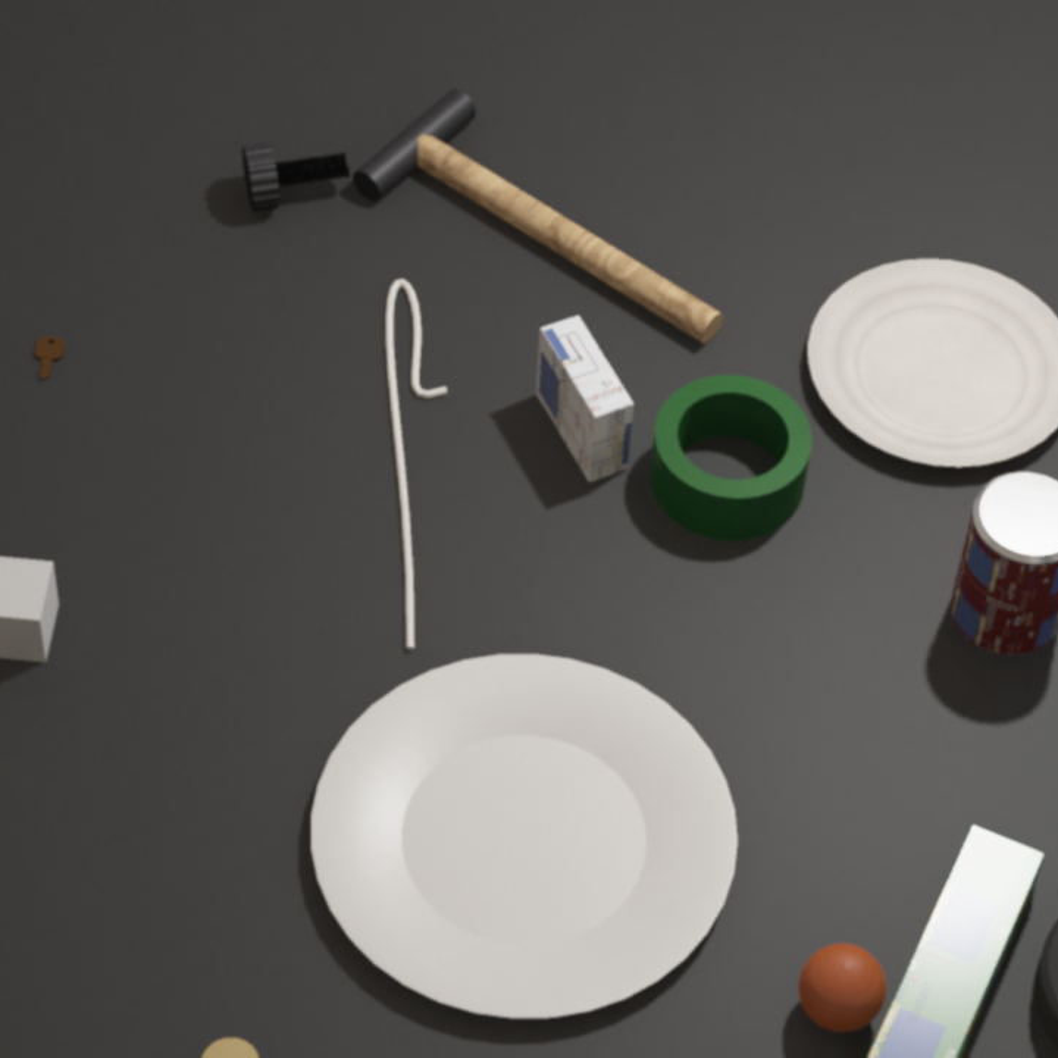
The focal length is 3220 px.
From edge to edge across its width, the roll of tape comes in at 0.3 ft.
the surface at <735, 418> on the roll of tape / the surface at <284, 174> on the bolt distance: 1.1 ft
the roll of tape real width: 0.3 ft
